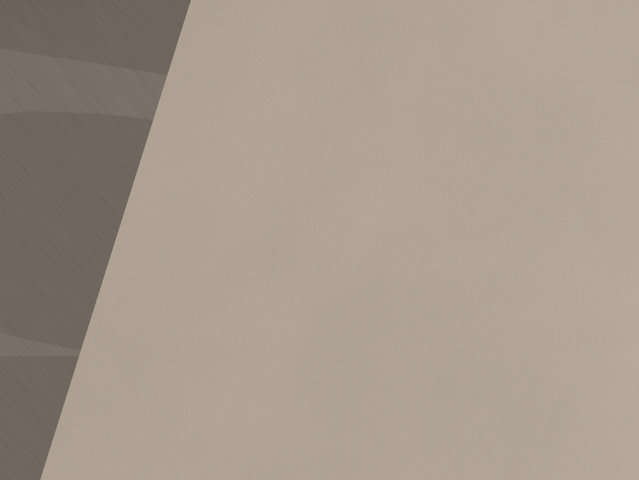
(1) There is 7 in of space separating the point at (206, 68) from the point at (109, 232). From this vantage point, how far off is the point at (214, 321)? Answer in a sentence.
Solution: That's 9.8 in.
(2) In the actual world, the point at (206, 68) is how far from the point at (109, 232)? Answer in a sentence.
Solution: The answer is 7 in.
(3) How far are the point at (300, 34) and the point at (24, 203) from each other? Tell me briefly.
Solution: 7.7 in
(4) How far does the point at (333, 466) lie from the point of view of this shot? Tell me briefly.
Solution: 9.7 in from the camera.
